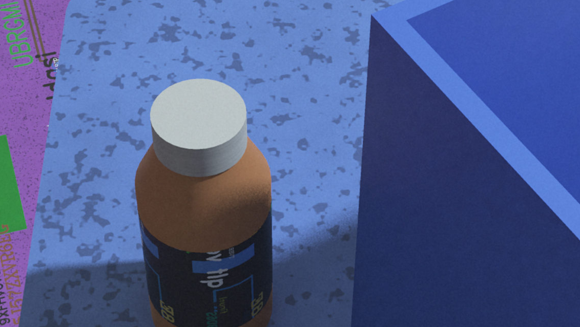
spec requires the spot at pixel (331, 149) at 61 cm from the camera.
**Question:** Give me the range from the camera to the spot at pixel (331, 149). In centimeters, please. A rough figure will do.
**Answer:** Depth: 55 cm.

